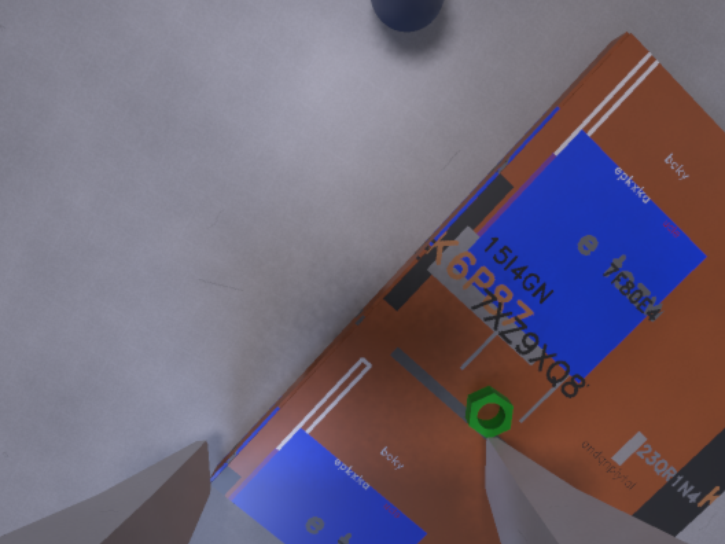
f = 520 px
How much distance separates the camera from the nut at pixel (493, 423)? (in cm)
15.9 centimeters.

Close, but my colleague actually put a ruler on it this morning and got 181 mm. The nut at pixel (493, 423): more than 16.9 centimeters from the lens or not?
Yes.

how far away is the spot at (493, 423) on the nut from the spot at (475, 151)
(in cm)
9.7 centimeters.

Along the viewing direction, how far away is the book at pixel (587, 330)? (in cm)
18 centimeters.

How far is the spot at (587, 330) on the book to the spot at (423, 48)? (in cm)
11.4 centimeters.

